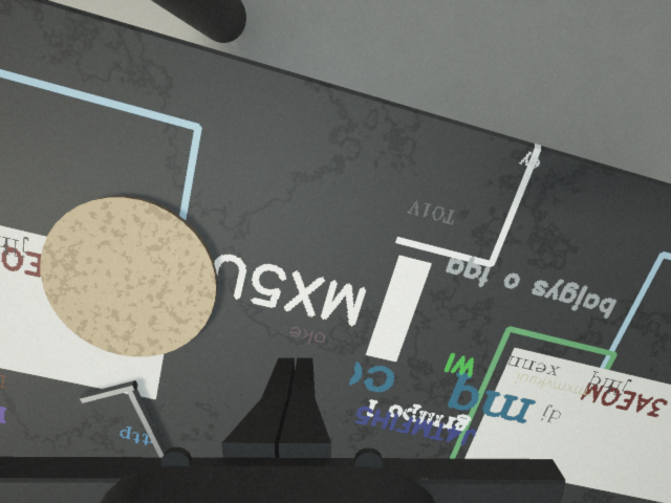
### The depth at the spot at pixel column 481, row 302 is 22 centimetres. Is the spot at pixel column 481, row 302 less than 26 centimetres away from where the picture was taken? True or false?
true

